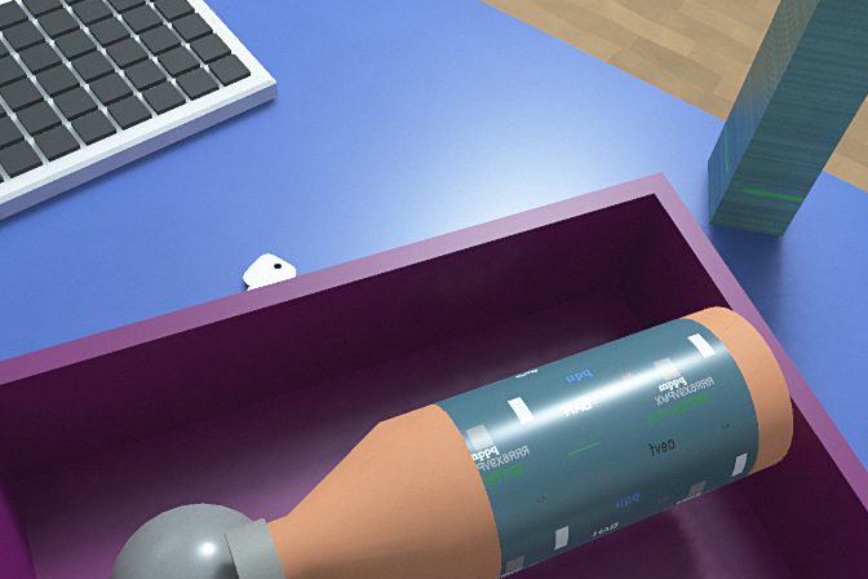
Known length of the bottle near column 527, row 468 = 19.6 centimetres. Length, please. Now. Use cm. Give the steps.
Actual span: about 19.6 cm (from the question)
Answer: 19.6 cm
